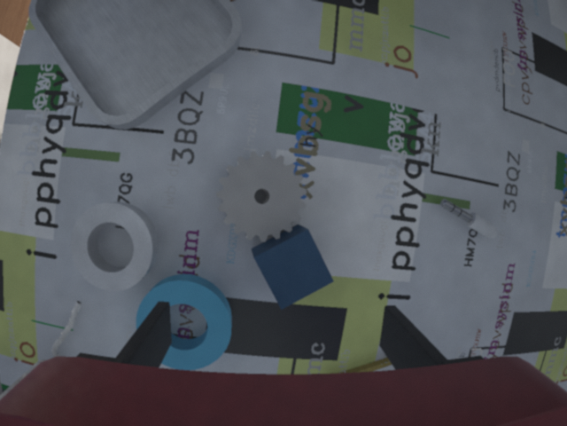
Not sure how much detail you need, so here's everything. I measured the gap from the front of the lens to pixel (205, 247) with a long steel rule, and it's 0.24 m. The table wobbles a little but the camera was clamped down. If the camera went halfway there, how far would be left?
0.12 m.
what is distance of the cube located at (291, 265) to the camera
Approx. 0.212 m.
